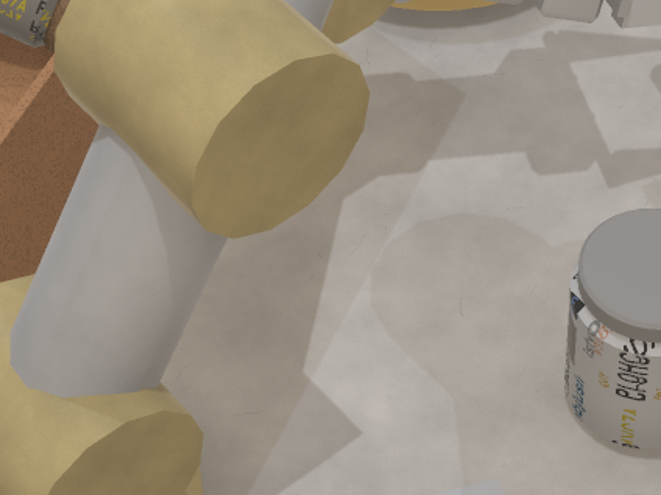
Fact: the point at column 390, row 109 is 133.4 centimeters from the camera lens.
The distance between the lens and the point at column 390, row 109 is 133.4 centimeters.
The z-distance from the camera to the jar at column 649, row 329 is 108.8 centimeters.
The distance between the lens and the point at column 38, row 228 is 117.4 centimeters.
